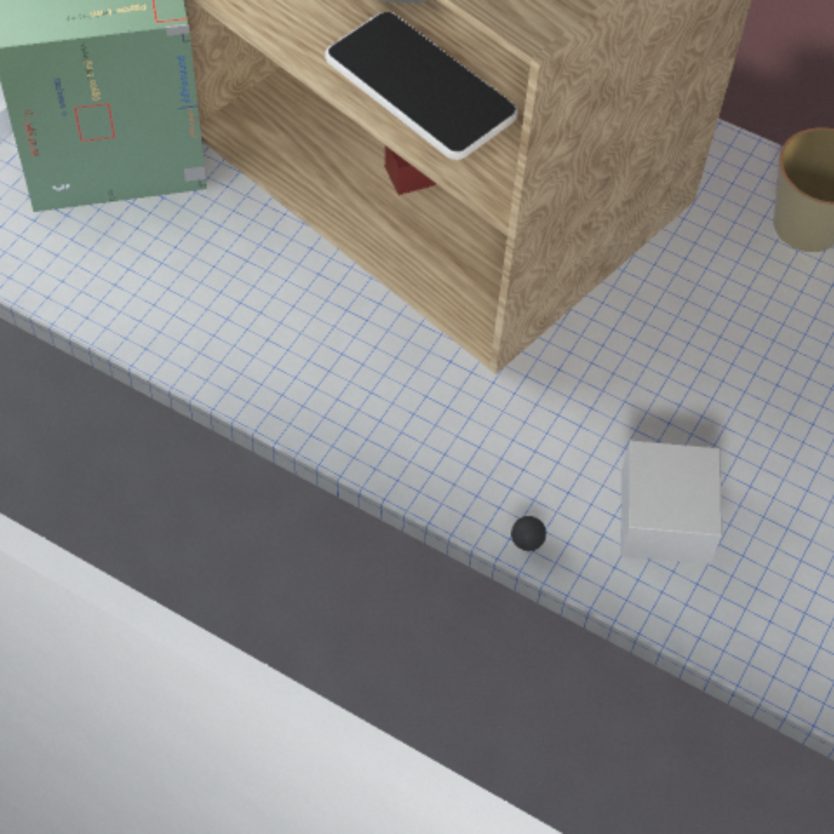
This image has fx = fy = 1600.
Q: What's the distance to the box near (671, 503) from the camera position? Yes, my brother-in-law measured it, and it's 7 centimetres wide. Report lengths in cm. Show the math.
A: Real size ≈ 7.0 cm (given)
Endpoints: (621, 499), (719, 505)
Apparent size = sqrt((719 - 621)^2 + (505 - 499)^2) = 98 px
Distance = focal length * real size / apparent size = 1600 * 7.0 / 98 = 114.3 cm
